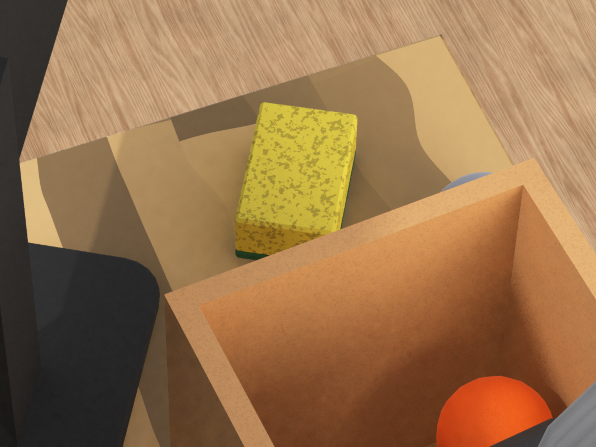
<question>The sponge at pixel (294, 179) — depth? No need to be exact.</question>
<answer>1.7 m</answer>
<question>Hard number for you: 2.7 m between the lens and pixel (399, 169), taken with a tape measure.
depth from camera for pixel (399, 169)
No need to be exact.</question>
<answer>2.7 m</answer>
